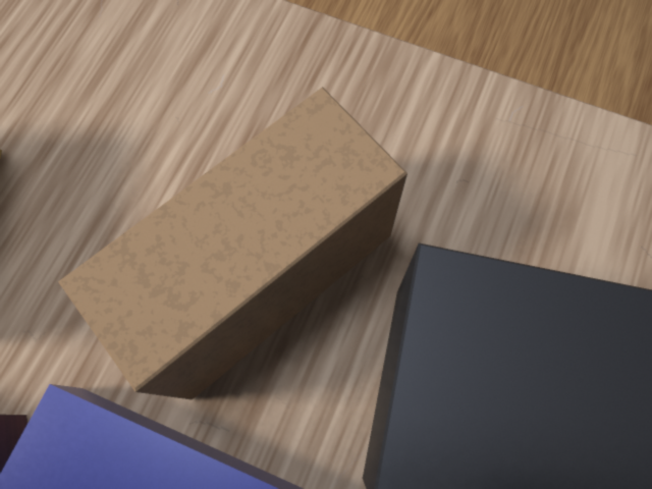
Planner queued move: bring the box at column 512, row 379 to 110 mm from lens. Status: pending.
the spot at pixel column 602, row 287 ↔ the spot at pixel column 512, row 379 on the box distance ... 38 mm
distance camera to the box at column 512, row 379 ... 151 mm
